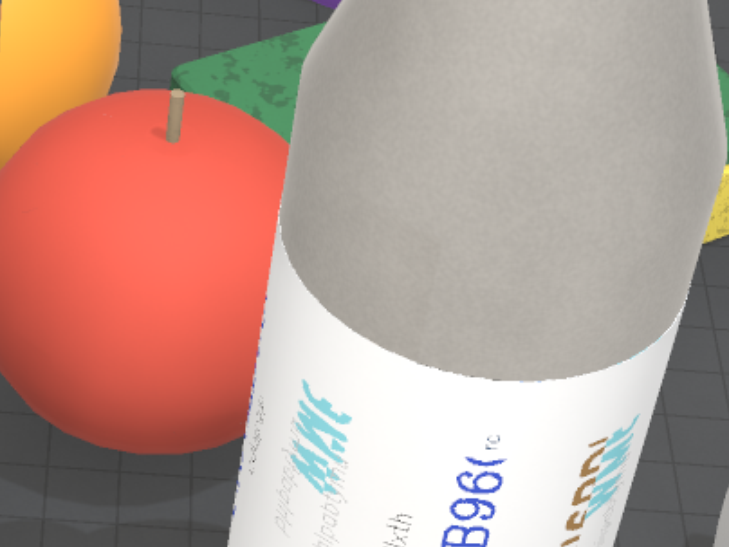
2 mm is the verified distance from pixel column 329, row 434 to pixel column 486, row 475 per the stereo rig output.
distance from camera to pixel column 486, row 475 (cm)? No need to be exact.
37 centimeters
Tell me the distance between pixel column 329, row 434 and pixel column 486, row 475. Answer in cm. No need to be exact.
I think there's been a mix-up: it looks like 2 centimeters, not 2 mm.
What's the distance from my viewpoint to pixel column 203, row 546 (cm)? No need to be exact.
48 centimeters
